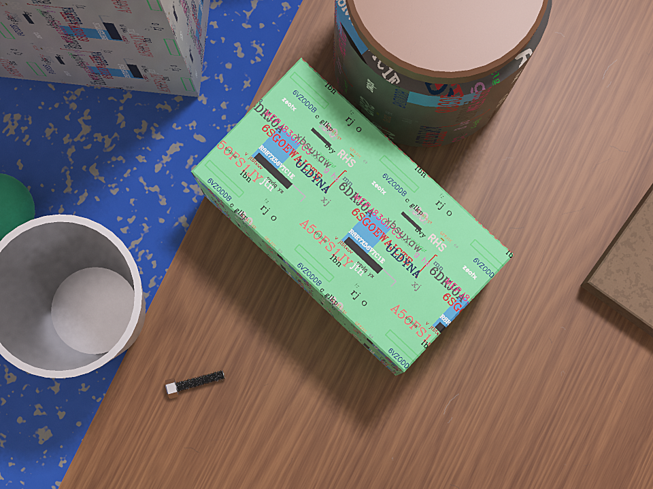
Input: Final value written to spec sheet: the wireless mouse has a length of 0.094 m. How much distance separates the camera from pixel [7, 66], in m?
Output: 0.676
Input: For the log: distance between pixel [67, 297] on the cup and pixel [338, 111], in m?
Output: 0.163
